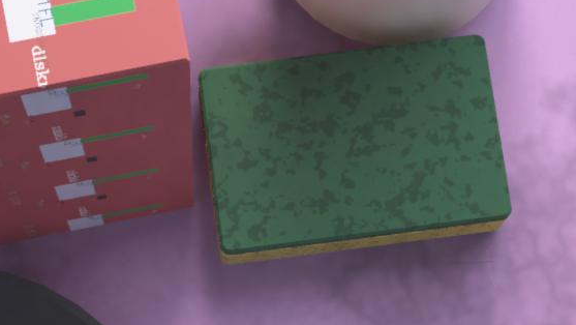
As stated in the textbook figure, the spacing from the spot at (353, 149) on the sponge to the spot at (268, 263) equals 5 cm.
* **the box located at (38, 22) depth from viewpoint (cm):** 51.1
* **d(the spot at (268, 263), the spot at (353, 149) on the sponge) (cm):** 5
